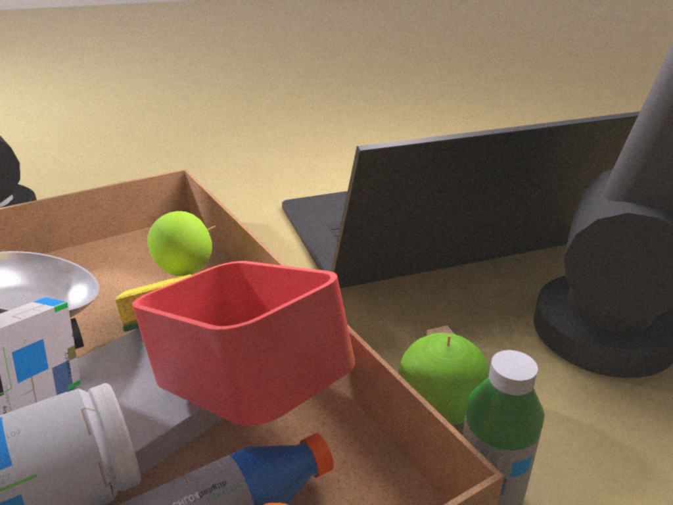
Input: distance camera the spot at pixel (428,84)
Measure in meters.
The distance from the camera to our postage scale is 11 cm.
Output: Roughly 1.48 metres
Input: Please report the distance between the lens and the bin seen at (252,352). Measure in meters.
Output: Roughly 0.389 metres
